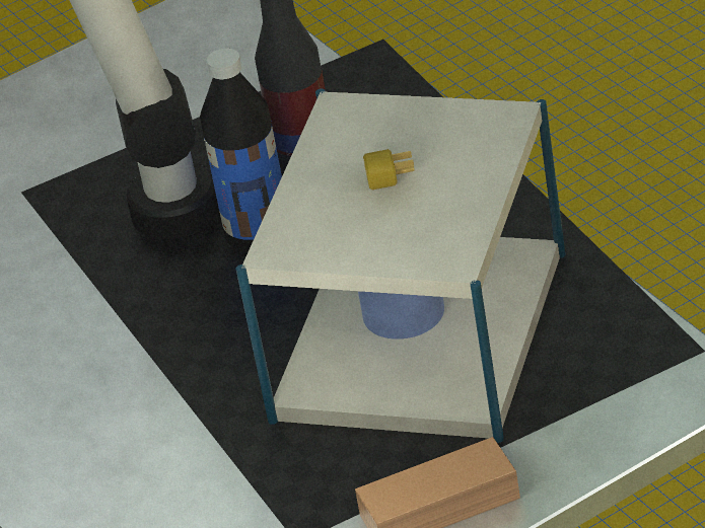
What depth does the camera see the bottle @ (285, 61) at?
2.9 m
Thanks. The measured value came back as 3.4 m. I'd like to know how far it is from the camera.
3.4 m
